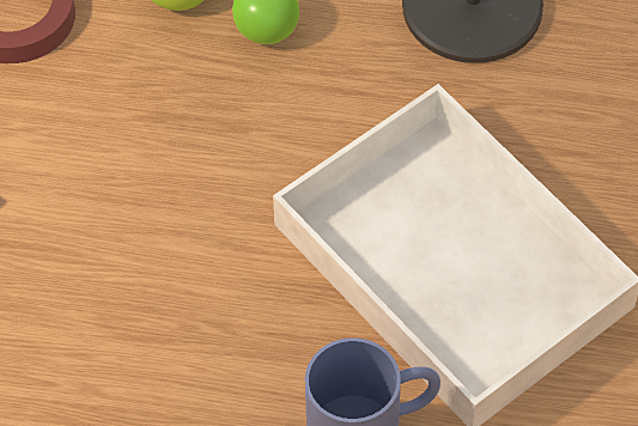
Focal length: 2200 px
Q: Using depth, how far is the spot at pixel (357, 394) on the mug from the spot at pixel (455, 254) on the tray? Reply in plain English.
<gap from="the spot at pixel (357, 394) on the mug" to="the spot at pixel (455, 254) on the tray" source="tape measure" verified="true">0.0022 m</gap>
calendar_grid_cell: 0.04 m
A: About 0.16 m, going by the photo. Is 0.0022 m a typo?
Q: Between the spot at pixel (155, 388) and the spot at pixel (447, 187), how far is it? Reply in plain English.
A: approx 0.32 m
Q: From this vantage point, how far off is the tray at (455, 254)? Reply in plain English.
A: Roughly 1.92 m from the viewpoint.
